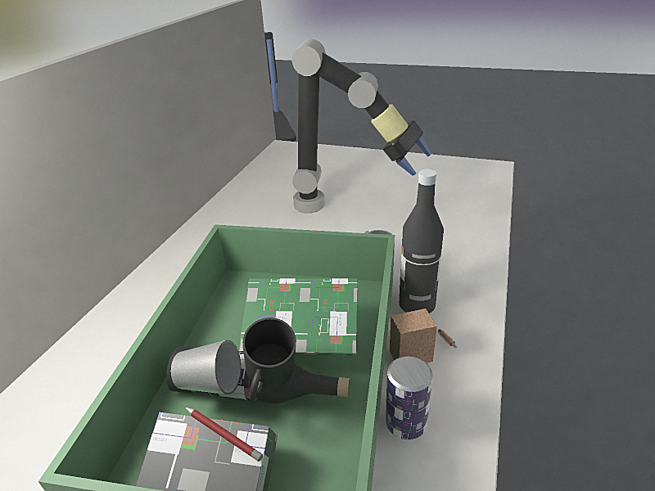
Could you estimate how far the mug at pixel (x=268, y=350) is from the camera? Maybe 79.1 cm.
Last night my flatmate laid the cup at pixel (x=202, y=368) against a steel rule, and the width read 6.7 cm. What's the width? Based on your figure, 6.7 cm.
